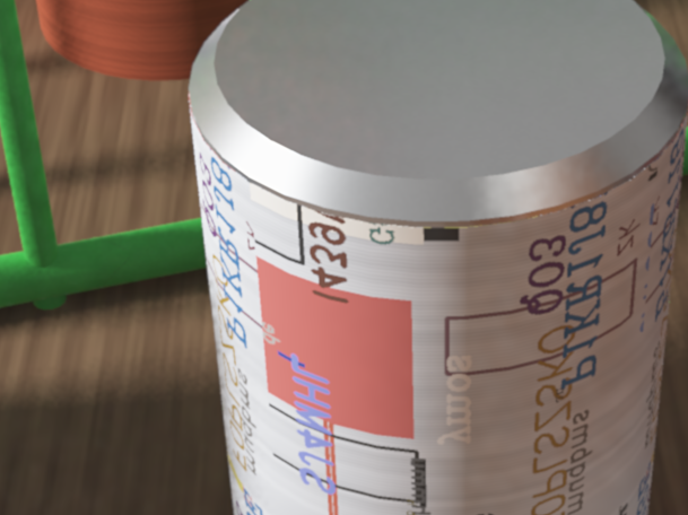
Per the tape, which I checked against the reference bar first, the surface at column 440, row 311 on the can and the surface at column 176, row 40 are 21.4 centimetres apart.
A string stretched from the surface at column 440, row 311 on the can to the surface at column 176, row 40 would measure 21.4 centimetres.
